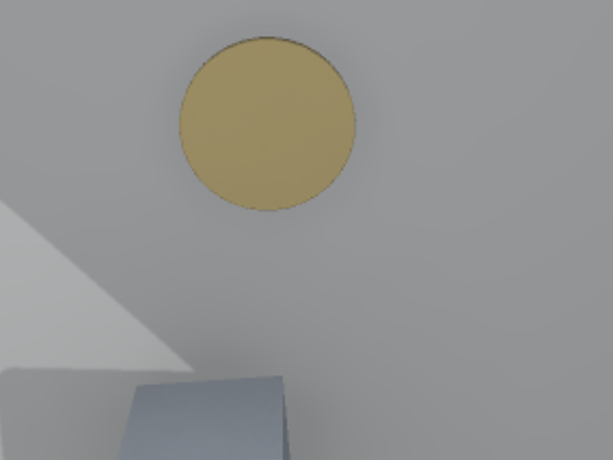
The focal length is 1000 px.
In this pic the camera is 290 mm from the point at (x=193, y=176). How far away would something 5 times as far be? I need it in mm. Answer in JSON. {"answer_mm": 1450}
